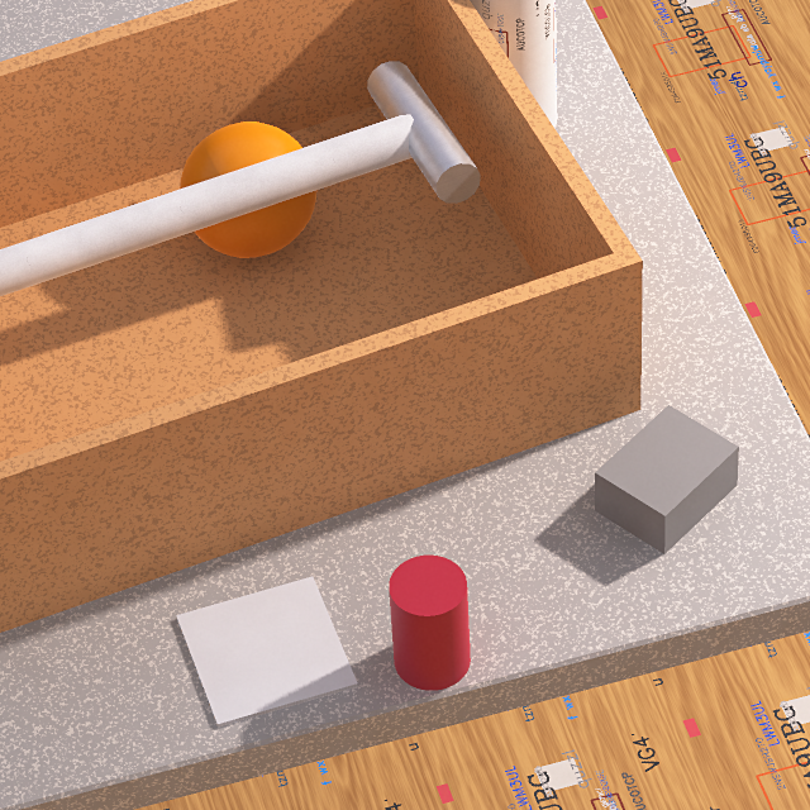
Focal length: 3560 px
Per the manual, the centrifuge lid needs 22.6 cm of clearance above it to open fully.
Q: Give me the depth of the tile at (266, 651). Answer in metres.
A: 1.89 m or so.
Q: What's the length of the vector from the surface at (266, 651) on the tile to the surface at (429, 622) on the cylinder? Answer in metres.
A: Around 0.11 m.
